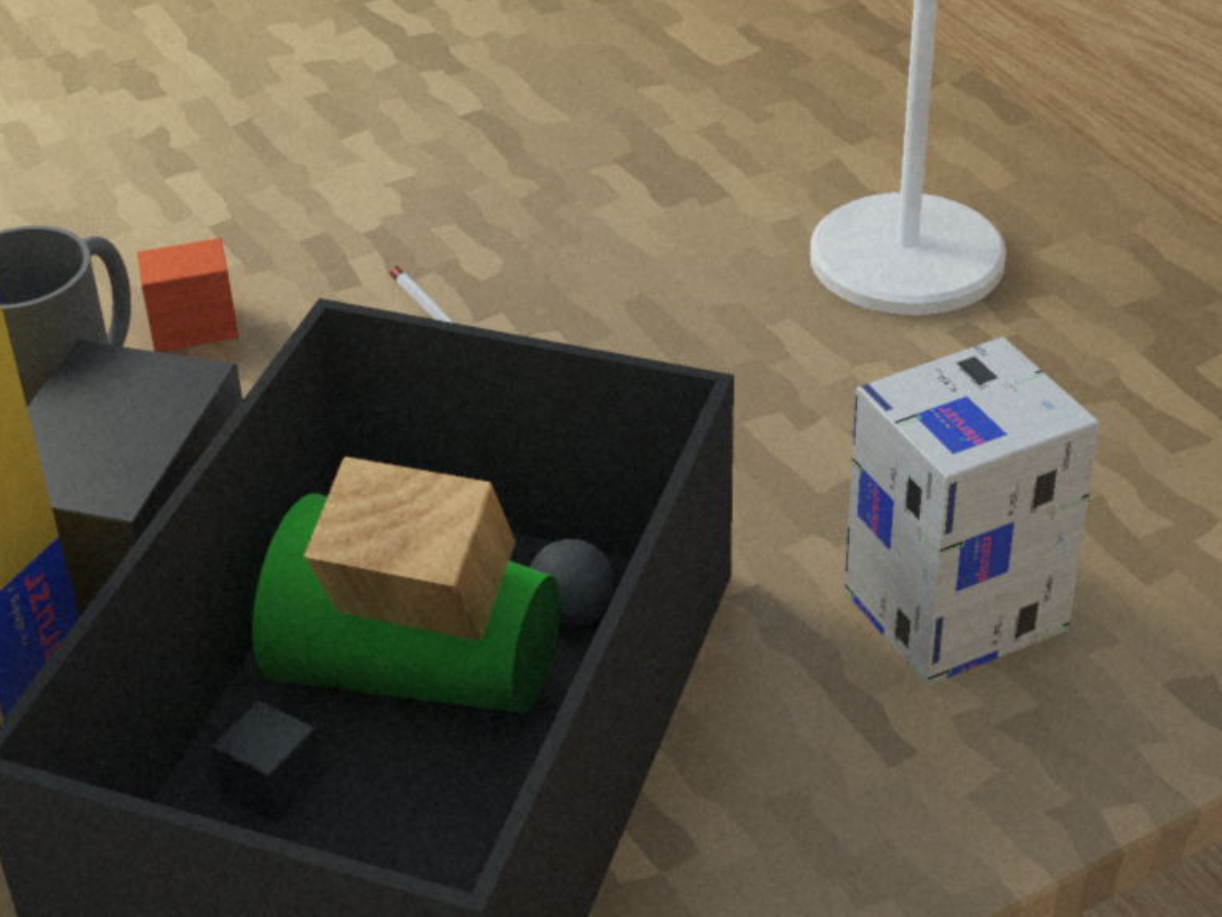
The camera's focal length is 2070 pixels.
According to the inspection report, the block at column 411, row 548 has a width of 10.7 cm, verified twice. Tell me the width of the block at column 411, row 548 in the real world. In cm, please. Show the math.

True span = 10.7 cm, as given
So the width is 10.7 cm.
